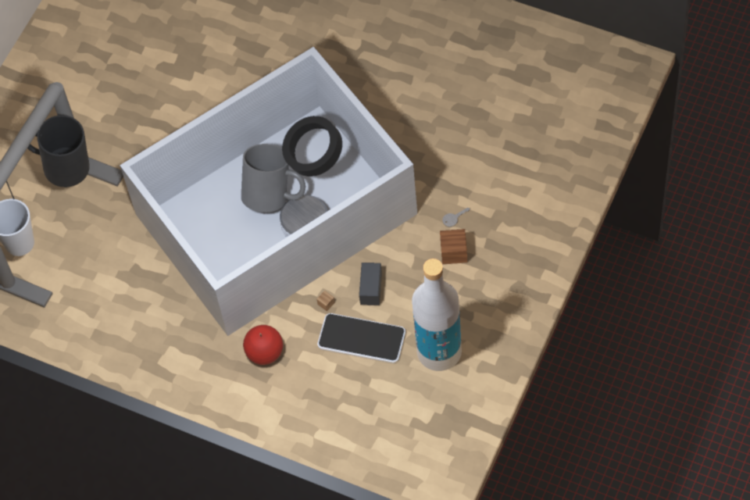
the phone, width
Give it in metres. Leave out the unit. 0.07
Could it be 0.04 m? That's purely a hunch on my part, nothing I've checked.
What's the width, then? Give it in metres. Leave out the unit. 0.07
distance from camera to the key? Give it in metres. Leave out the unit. 3.69
